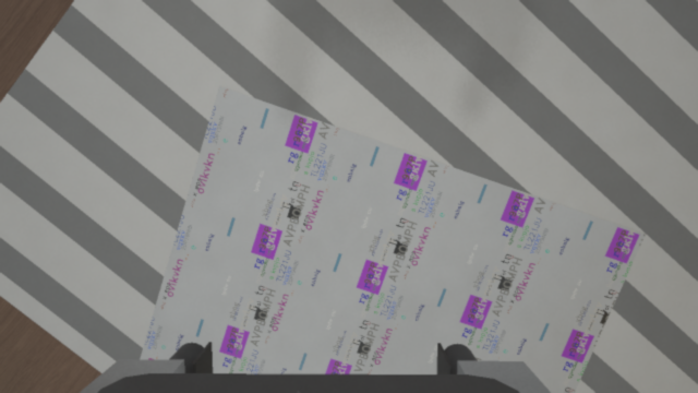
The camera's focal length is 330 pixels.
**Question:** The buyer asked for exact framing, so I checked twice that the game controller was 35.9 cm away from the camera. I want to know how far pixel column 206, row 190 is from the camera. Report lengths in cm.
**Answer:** 21.8 cm

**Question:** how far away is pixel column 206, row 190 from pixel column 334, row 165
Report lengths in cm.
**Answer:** 8.6 cm

